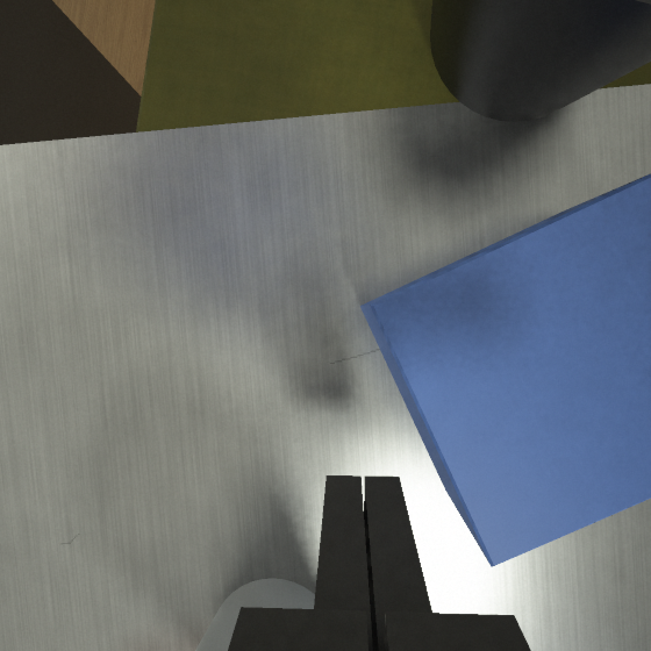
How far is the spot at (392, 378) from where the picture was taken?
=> 16.2 centimeters
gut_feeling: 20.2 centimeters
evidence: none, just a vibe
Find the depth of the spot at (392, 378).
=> 16.2 centimeters
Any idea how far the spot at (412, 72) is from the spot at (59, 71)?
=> 67 centimeters
